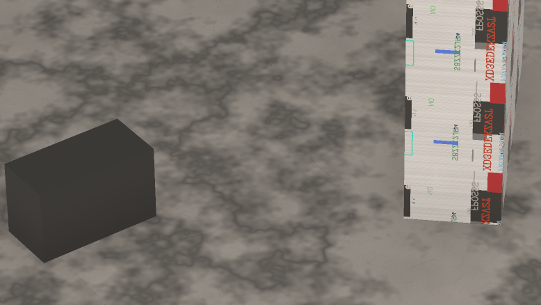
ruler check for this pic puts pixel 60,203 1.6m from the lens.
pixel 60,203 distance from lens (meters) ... 1.6
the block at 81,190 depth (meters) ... 1.6
